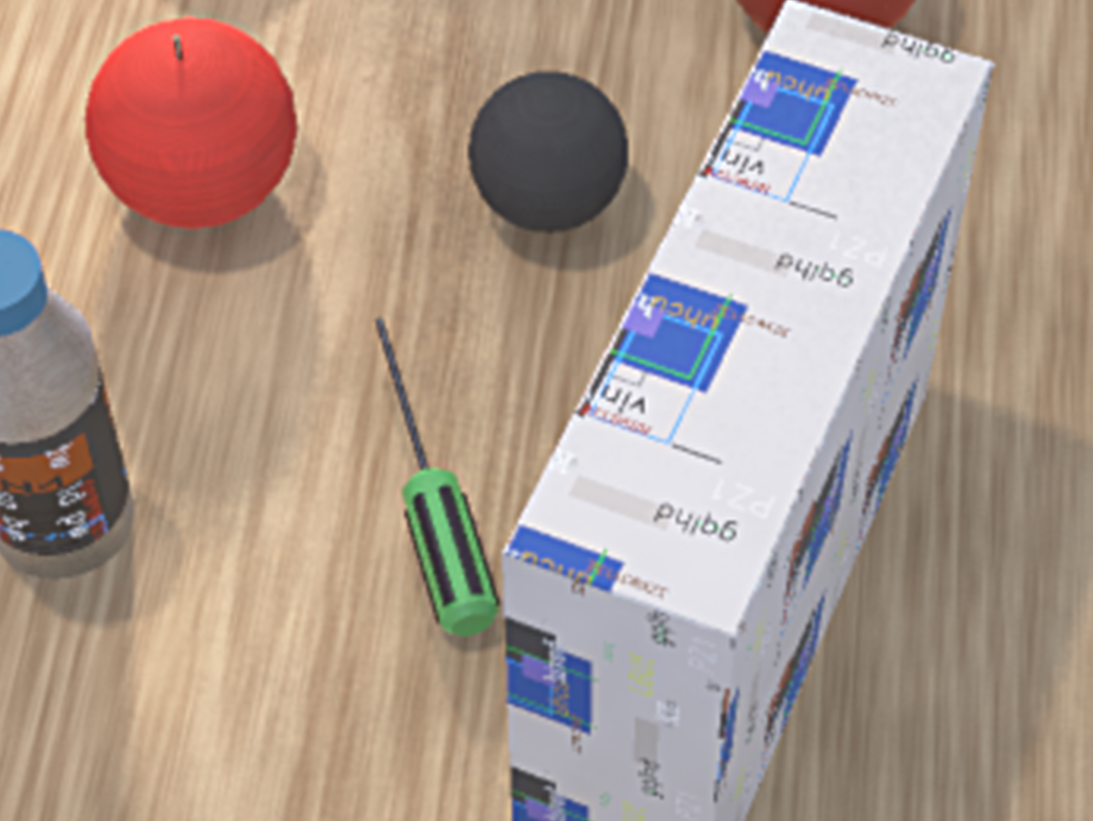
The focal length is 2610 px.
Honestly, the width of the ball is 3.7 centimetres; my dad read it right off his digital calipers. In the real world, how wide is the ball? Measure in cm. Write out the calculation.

Physical span = 3.7 cm (from the question)
Answer: 3.7 cm
